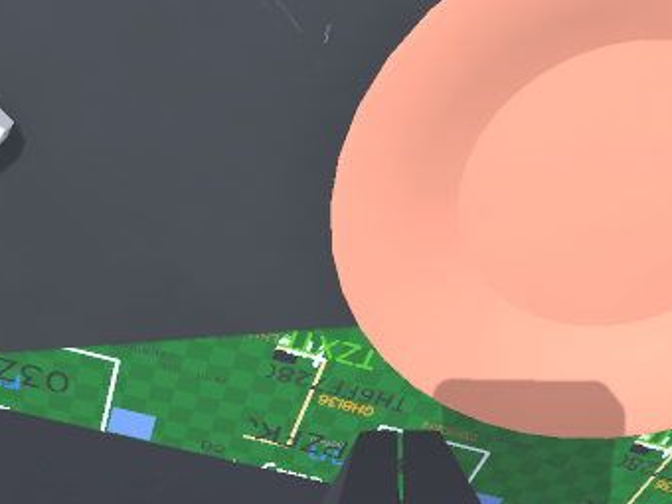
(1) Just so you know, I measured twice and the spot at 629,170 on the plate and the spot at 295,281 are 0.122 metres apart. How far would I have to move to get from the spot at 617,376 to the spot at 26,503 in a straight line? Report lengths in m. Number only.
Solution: 1.321
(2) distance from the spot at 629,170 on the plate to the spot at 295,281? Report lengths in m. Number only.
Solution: 0.122
